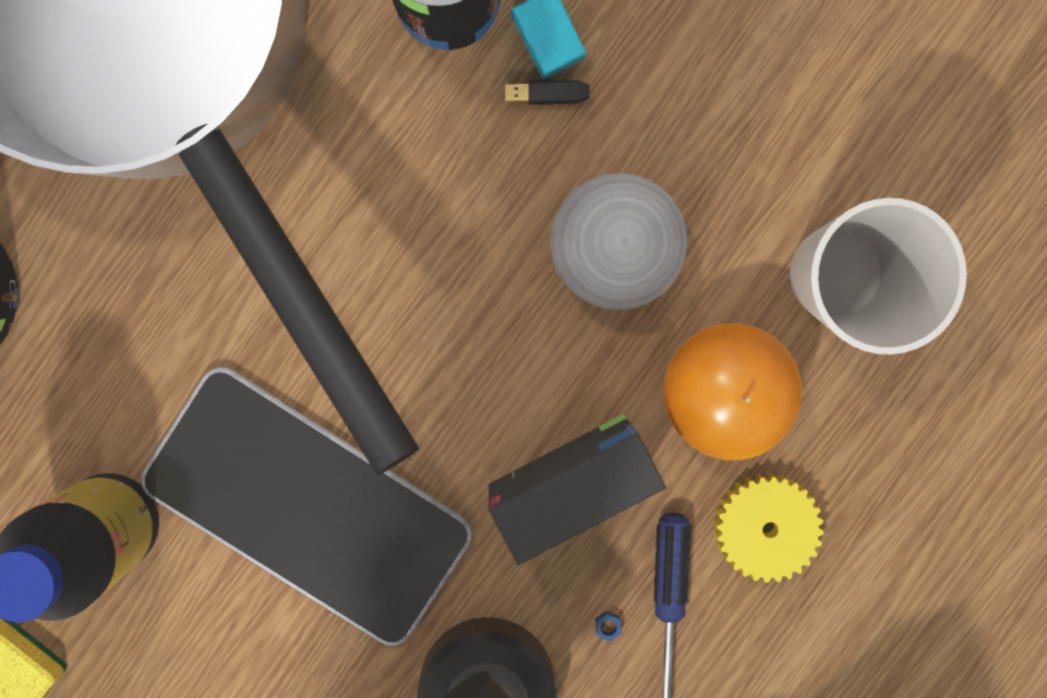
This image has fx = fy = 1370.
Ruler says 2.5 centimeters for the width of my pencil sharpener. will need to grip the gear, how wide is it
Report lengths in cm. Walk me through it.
Depth ≈ 70.2 cm
Endpoints: (730, 561), (806, 494)
Size in the image = √((806 − 730)² + (561 − 494)²) = 101 px
Real size = depth × size in the image / focal length = 70.2 × 101 / 1370 = 5.2 cm
